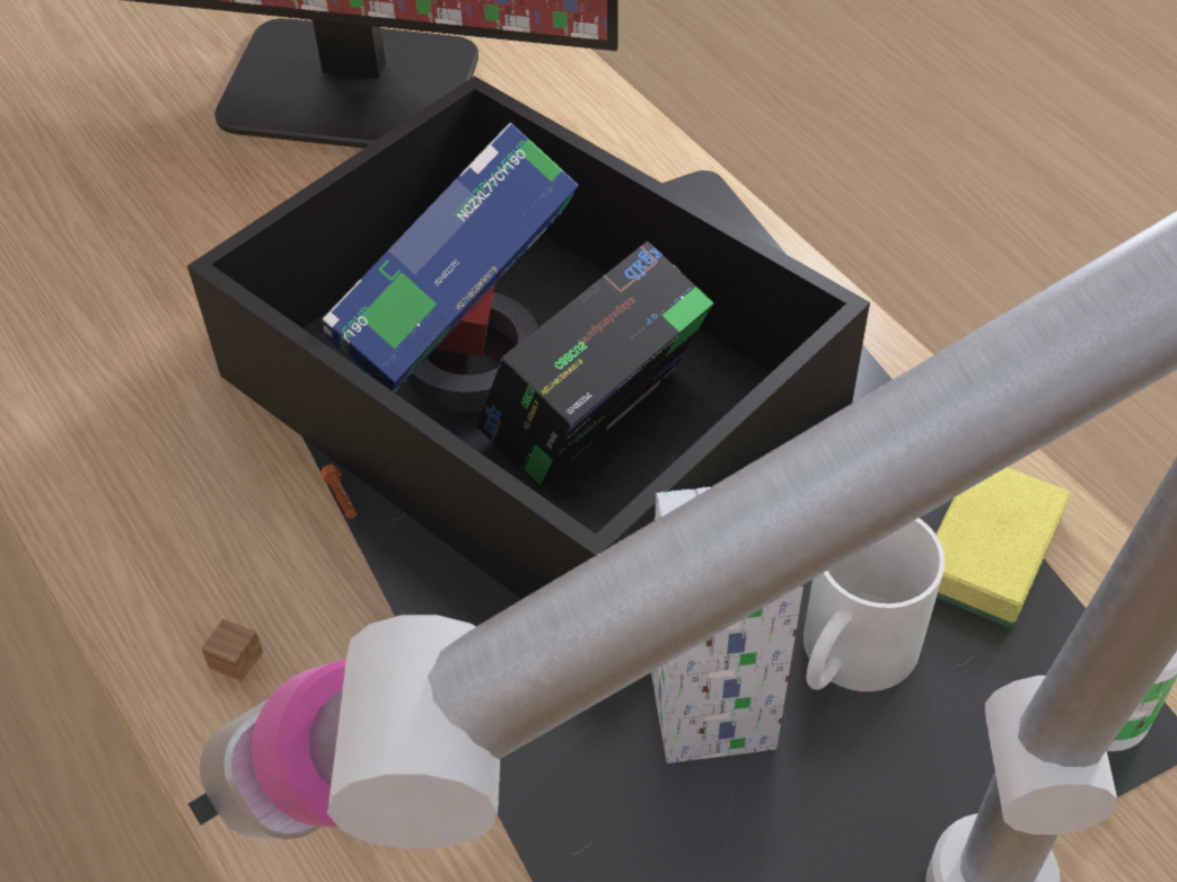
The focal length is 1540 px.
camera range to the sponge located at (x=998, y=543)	43 inches
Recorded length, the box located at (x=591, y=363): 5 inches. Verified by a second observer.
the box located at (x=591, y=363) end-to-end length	5 inches
